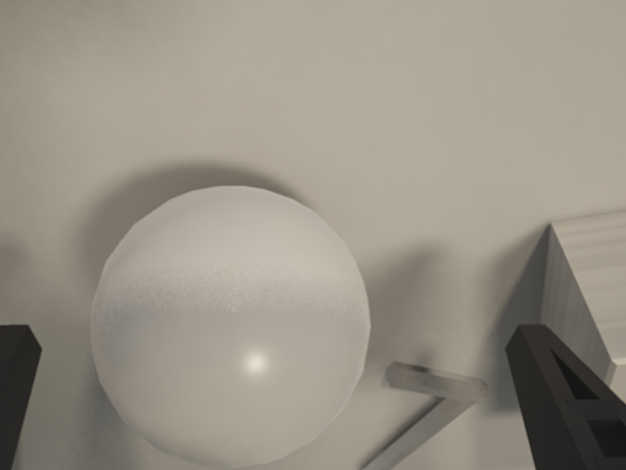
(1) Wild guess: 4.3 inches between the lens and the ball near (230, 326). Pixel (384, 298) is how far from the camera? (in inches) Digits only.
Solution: 6.1
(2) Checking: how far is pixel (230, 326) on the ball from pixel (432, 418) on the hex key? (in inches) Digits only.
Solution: 5.3
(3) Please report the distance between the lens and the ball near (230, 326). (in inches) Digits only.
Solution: 3.4
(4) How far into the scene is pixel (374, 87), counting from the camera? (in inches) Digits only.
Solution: 4.2
